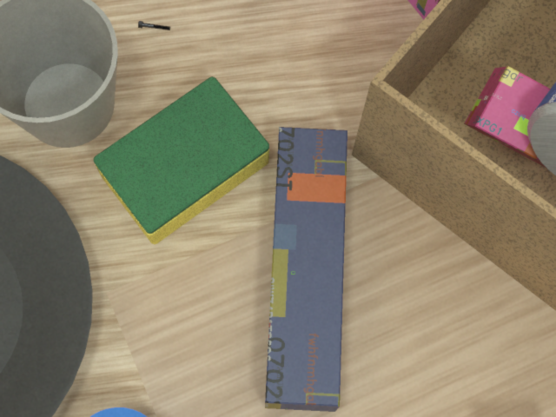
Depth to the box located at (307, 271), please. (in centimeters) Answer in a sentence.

The camera is separated from the box located at (307, 271) by 58.7 cm.

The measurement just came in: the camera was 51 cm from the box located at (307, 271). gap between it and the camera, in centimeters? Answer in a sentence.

The box located at (307, 271) is at a depth of 51 cm.

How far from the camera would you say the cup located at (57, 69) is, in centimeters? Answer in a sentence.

The z-distance from the camera to the cup located at (57, 69) is 57.4 cm.

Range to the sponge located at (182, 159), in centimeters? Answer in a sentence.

The distance from the camera to the sponge located at (182, 159) is 53.2 cm.

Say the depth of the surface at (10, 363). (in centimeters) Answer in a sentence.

The surface at (10, 363) has a depth from the camera of 52.3 cm.

